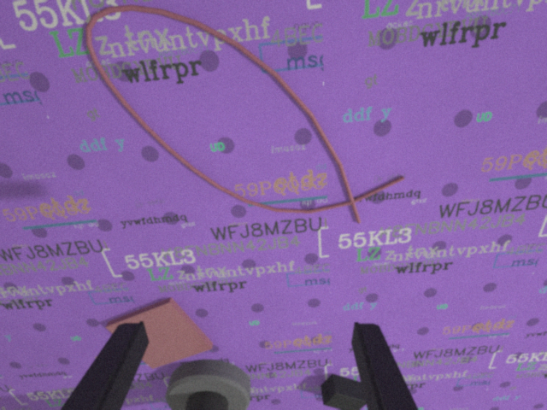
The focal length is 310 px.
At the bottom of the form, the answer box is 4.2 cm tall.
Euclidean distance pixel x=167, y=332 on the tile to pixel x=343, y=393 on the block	19.2 cm
